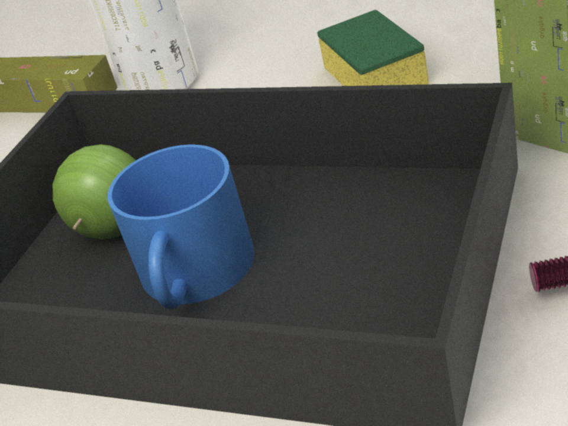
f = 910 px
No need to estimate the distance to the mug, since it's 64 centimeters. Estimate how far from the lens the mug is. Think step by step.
Depth = 64.0 cm, as given
Answer: 64.0 cm
